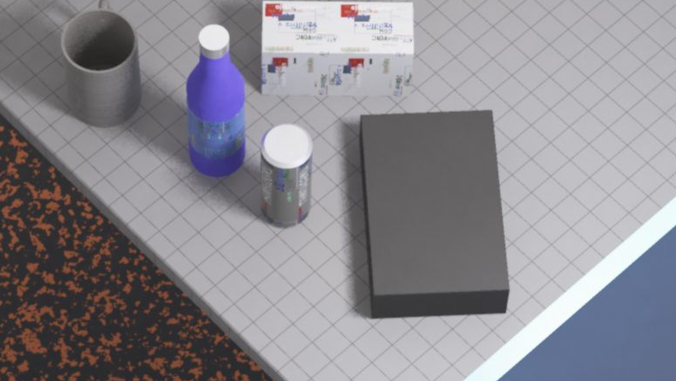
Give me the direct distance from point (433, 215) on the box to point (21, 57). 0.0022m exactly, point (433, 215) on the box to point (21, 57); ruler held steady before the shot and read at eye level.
0.0022m can't be right. It looks like about 0.5m.

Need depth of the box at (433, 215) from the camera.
Depth: 3m.

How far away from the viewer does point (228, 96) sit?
I'd say 2.95m.

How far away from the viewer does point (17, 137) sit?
3.96m or so.

